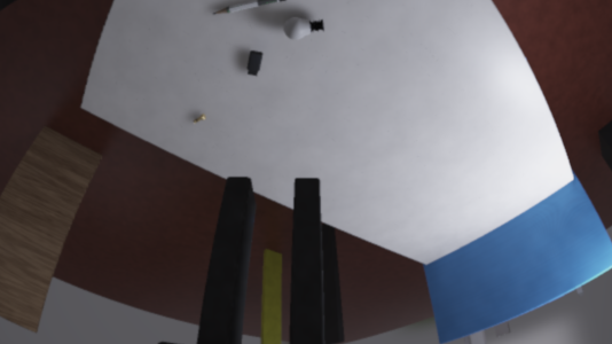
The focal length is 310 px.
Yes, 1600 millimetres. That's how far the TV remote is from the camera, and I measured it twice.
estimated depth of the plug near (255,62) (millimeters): 400
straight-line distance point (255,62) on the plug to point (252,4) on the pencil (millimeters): 84
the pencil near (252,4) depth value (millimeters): 339
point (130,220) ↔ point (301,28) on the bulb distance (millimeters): 2089
